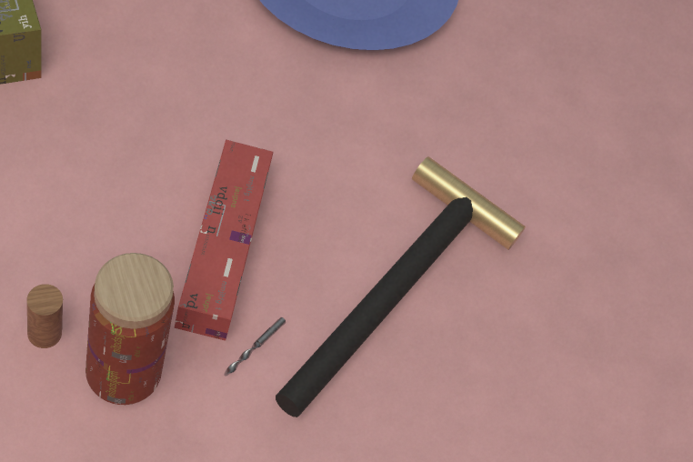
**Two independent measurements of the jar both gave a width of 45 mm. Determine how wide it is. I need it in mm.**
45

